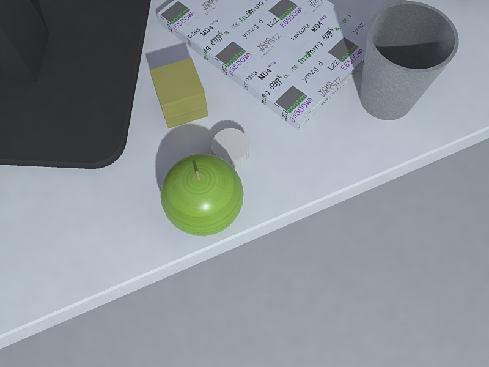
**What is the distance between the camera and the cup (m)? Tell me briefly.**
Estimated at 0.438 m.

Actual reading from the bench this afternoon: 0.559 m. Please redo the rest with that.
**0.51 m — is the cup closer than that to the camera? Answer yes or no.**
no

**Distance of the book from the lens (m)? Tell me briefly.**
0.605 m.

